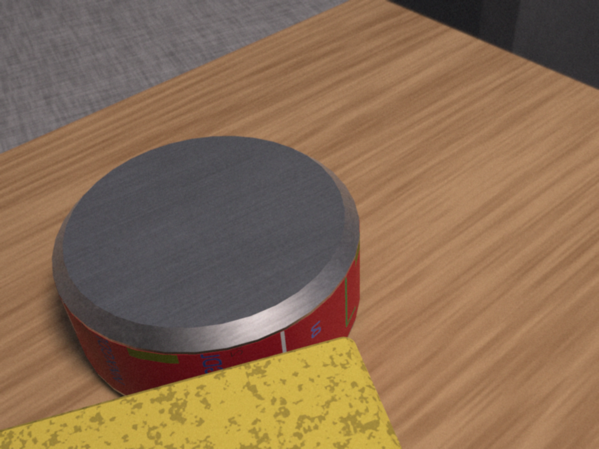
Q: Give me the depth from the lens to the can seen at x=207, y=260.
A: 17.7 centimeters
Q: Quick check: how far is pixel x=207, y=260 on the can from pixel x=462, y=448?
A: 8 centimeters
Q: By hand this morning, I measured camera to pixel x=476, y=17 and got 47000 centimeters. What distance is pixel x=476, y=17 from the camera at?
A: 47000 centimeters can't be right. It looks like about 217.5 centimeters.
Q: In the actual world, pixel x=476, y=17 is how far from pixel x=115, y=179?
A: 216.3 centimeters
